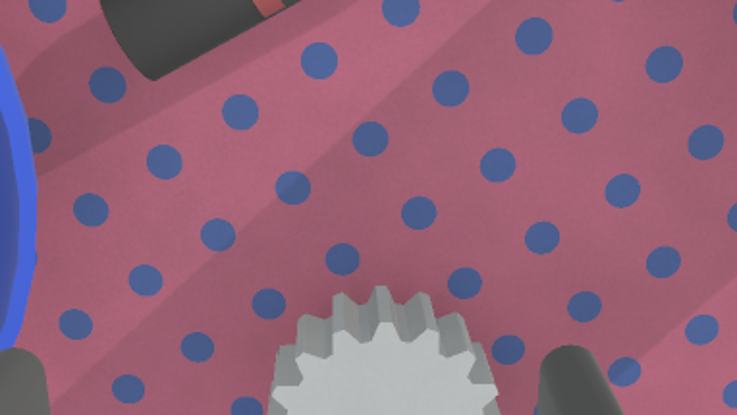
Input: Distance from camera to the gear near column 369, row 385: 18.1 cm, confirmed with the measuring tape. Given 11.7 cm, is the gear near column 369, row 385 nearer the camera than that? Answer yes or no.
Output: no
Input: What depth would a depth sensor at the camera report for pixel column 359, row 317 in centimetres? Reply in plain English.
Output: Pixel column 359, row 317 is at a depth of 18.9 cm.
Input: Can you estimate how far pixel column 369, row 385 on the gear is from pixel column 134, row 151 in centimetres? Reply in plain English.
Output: The segment joining pixel column 369, row 385 on the gear and pixel column 134, row 151 has a length of 6.5 cm.
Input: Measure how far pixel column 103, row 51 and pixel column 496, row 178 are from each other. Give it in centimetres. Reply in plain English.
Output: The distance from pixel column 103, row 51 to pixel column 496, row 178 is 8.1 cm.
